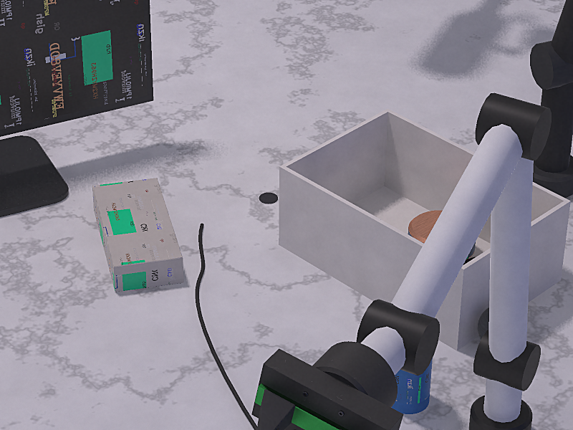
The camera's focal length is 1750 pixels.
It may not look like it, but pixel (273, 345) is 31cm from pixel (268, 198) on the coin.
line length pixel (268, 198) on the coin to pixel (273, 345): 31cm
